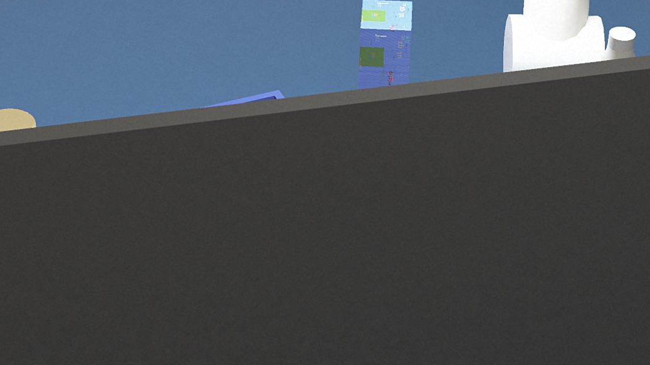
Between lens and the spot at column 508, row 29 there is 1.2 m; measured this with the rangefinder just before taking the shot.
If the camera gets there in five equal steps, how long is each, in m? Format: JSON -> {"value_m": 0.24}
